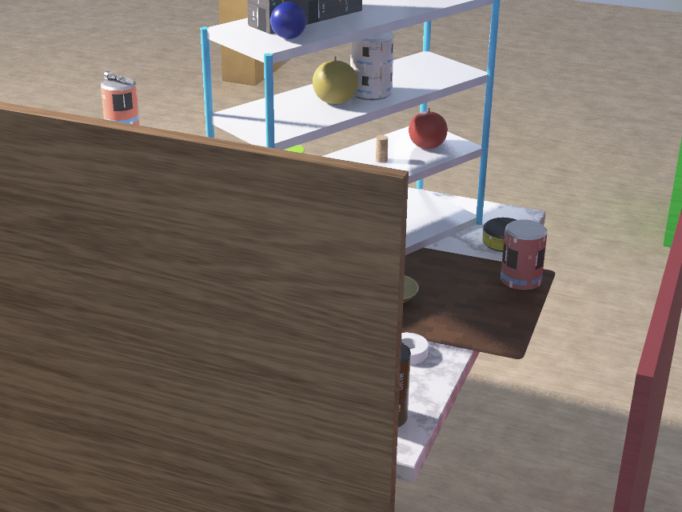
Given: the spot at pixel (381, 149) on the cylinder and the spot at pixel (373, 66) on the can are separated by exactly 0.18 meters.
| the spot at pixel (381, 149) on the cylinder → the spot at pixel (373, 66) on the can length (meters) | 0.18 |
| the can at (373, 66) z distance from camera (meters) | 1.7 |
